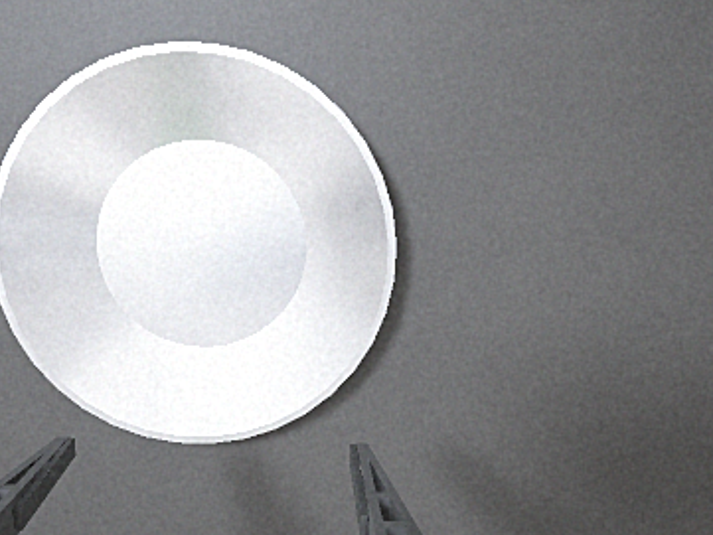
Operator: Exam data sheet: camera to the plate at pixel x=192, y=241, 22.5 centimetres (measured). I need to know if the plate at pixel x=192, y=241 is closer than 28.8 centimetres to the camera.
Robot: yes
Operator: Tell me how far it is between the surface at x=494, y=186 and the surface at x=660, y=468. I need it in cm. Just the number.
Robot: 13.3
